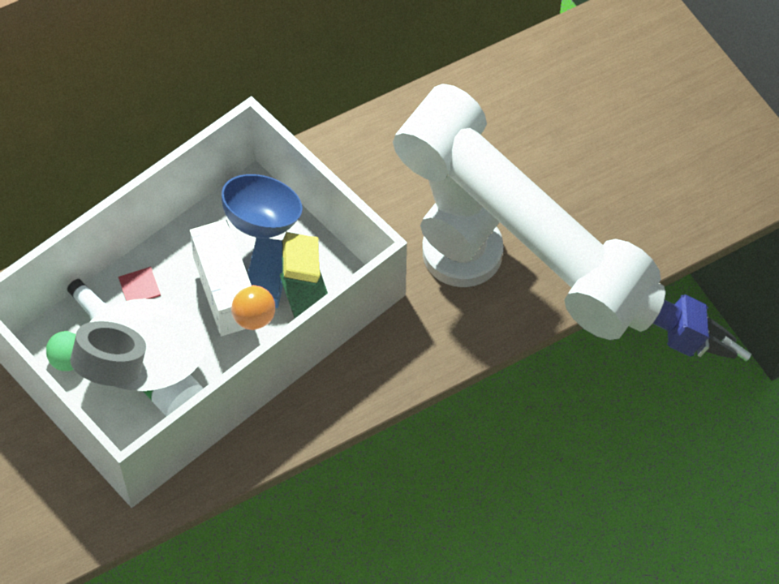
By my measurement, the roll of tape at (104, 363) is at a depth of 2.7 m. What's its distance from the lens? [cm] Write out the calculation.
Distance from the camera = 270.0 cm (your figure)
There's nothing to calculate: the depth is 270.0 cm.
